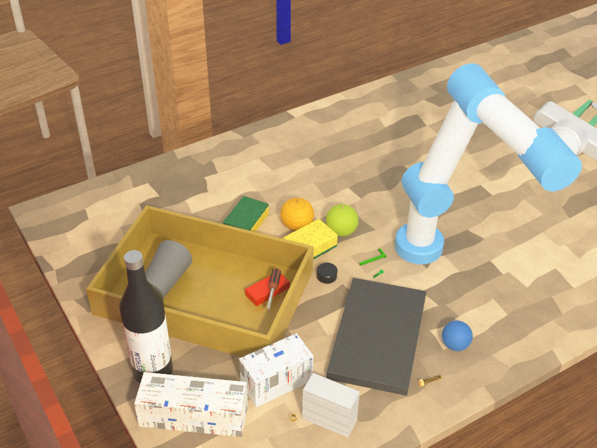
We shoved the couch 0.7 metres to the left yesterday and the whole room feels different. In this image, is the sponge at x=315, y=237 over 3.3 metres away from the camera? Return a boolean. false
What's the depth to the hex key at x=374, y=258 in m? 1.8 metres or so.
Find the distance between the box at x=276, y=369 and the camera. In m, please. Roughly 1.5 metres from the viewpoint.
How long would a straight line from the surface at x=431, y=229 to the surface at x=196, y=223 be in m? Somewhere around 0.5 metres.
